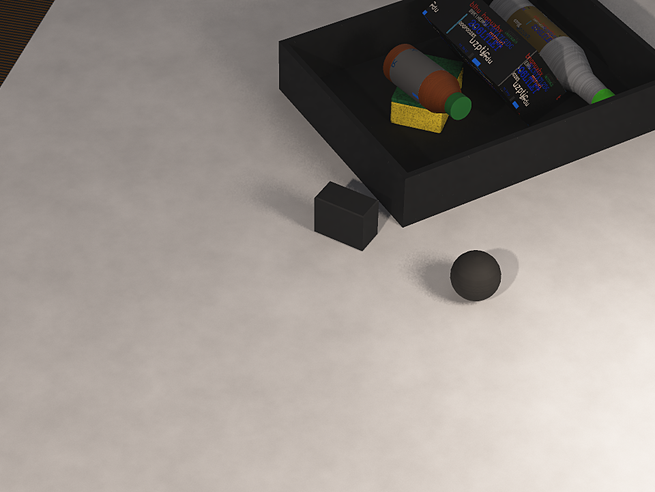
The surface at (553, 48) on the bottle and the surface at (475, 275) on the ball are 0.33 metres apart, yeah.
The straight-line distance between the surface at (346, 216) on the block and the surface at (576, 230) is 0.22 metres.
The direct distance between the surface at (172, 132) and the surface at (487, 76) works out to 0.31 metres.
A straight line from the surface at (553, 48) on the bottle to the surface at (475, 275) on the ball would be 0.33 metres long.
